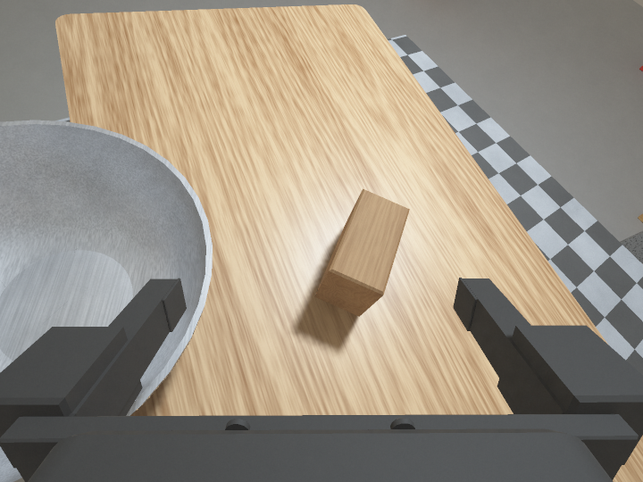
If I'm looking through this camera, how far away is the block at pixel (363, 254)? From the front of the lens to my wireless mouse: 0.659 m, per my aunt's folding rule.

0.197 m

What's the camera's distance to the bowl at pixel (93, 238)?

0.217 m

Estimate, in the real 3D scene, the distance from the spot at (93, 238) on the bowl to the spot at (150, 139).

0.096 m

